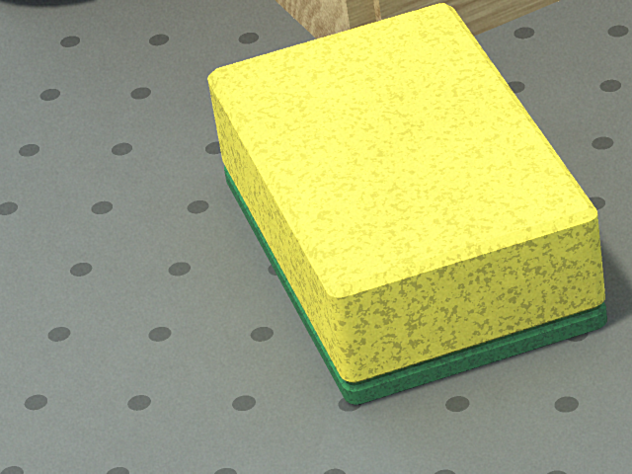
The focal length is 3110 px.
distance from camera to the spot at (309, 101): 0.78m
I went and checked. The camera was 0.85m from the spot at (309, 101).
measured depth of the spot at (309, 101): 0.85m
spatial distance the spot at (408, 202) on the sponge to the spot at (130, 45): 0.17m
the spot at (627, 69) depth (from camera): 0.91m
